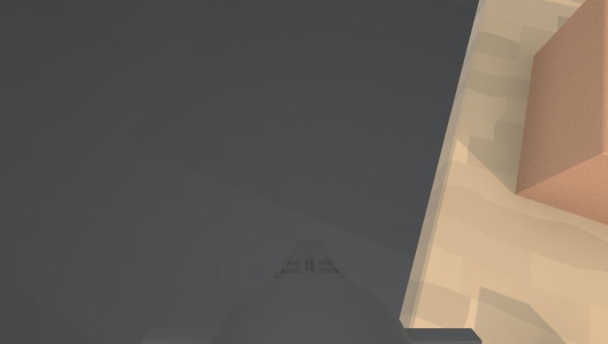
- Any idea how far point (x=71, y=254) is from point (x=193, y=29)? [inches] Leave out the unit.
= 41.2
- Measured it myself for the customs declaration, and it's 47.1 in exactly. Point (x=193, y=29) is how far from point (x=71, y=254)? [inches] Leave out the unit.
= 47.1
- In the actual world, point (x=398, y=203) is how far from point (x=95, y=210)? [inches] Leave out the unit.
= 47.6
